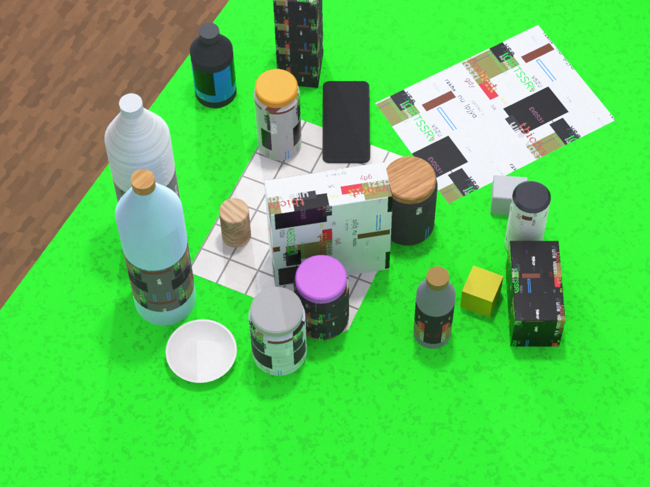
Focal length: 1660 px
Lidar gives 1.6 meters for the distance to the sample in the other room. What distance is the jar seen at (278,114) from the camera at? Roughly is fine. about 2.4 meters
